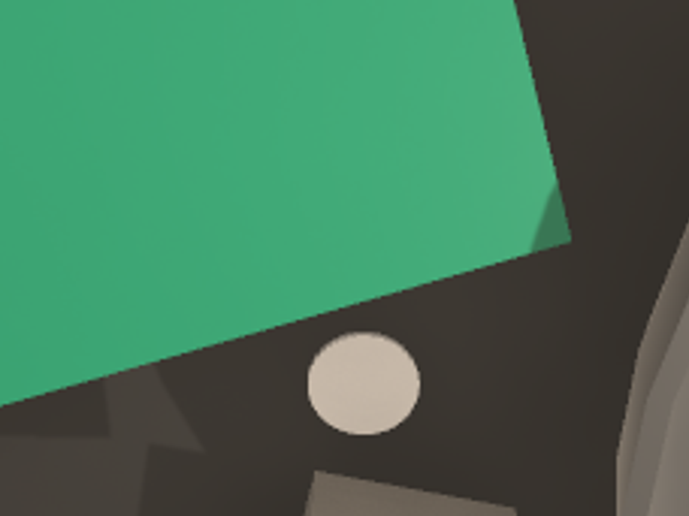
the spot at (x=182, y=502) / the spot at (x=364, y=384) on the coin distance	2 inches
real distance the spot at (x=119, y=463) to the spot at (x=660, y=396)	5 inches
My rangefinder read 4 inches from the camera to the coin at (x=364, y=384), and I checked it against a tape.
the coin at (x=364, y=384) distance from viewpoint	4 inches
